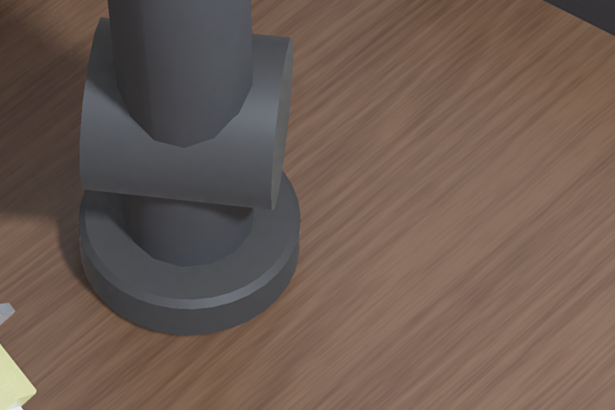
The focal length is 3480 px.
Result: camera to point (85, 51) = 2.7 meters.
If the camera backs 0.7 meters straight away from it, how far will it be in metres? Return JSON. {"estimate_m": 3.4}
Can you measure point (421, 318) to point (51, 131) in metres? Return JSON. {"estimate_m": 0.33}
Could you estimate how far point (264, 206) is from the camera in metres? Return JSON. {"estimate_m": 2.44}
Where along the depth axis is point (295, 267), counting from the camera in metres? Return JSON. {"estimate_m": 2.57}
